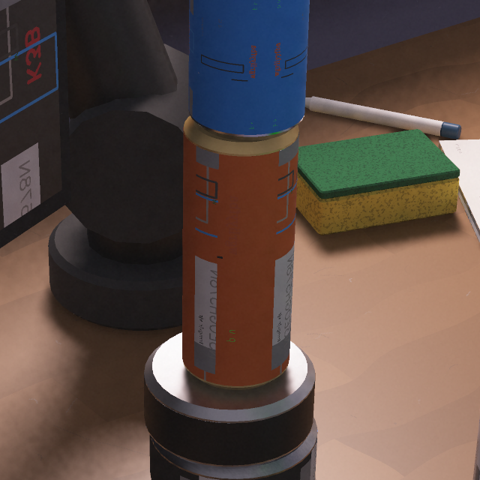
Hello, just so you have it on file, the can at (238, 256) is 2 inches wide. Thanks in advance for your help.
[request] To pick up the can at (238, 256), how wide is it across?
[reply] 2 inches wide.
